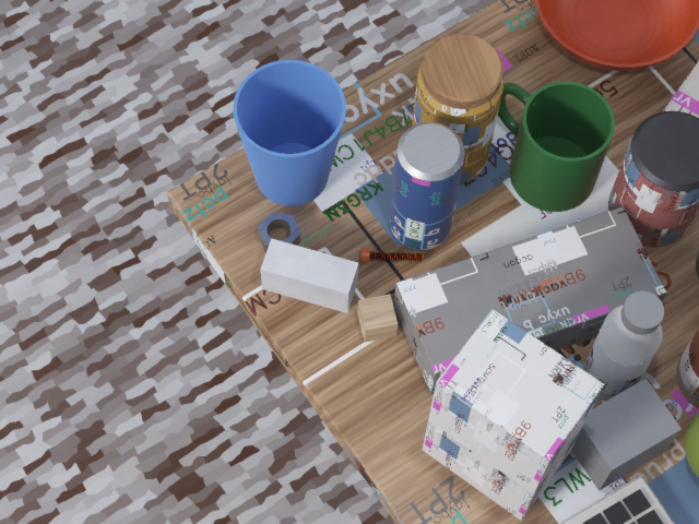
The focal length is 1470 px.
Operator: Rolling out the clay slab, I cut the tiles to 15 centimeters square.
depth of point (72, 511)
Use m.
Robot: 1.901 metres
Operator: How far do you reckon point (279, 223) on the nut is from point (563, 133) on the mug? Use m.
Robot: 0.265 metres
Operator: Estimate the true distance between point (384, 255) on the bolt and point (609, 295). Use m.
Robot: 0.193 metres
